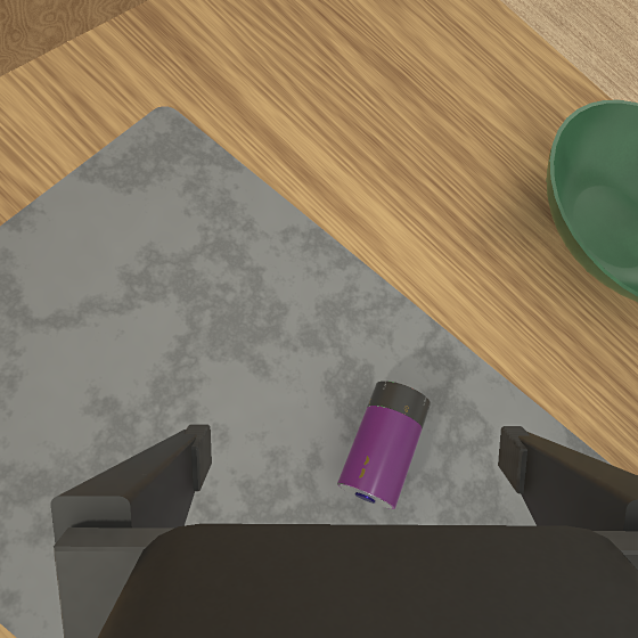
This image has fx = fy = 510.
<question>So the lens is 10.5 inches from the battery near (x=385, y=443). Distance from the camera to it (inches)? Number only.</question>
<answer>10.5</answer>
